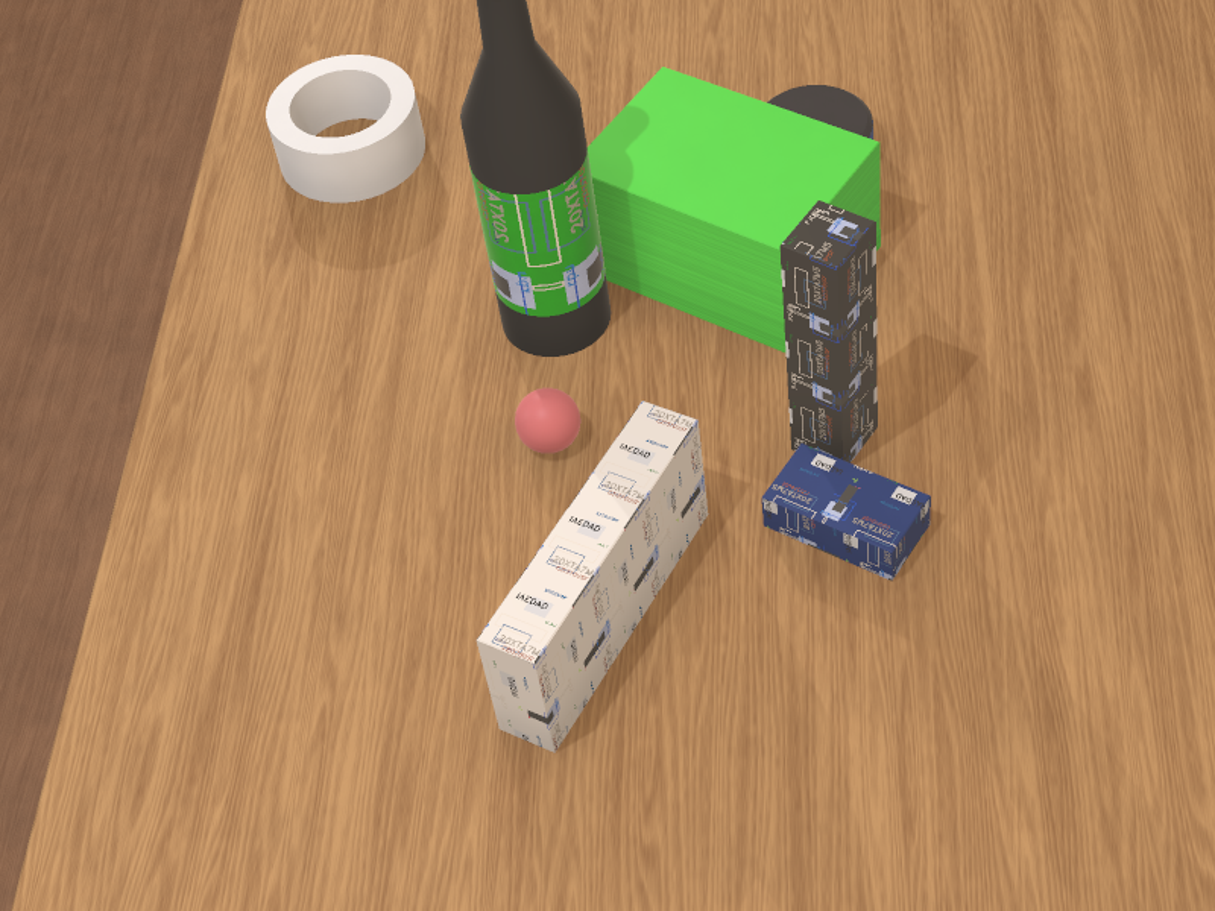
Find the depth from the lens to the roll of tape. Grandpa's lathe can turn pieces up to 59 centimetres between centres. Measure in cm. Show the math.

Actual size ≈ 10.9 cm
Edges: (273, 147), (417, 110)
Size in the image = √((417 − 273)² + (147 − 110)²) = 149 px
Focal length ≈ 2110 px
Depth = focal length × actual size ÷ size in the image = 2110 × 10.9 ÷ 149 = 154.4 cm
